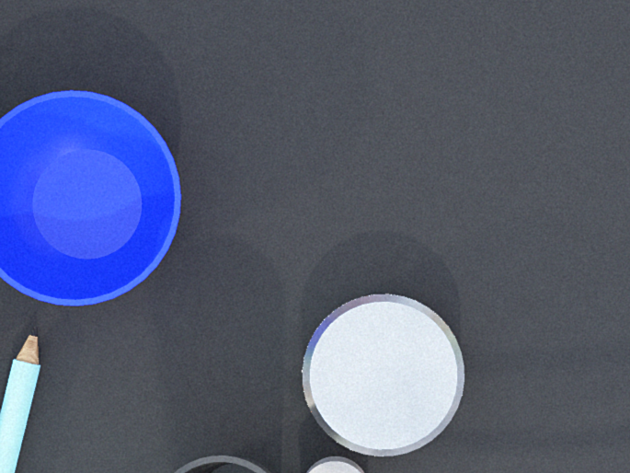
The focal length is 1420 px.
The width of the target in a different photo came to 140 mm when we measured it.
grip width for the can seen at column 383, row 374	84 mm
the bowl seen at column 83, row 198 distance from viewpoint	770 mm
